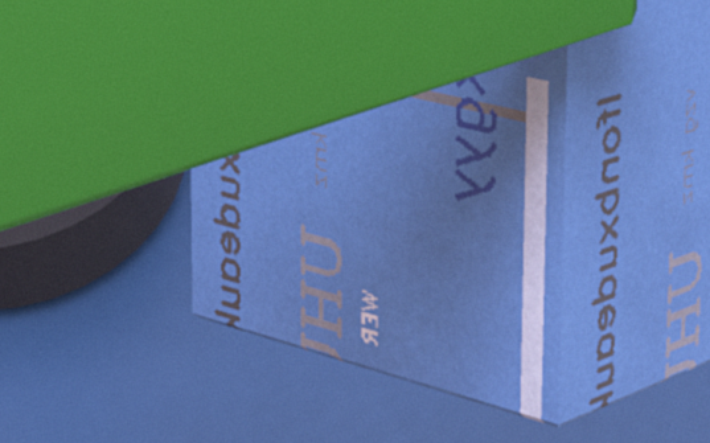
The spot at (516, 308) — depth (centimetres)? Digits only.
35.7
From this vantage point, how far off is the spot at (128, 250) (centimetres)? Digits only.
69.4
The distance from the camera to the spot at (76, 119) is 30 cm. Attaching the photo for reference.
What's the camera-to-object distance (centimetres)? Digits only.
30
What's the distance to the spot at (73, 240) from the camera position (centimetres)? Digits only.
69
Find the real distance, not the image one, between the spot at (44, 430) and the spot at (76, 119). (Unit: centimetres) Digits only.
39.8
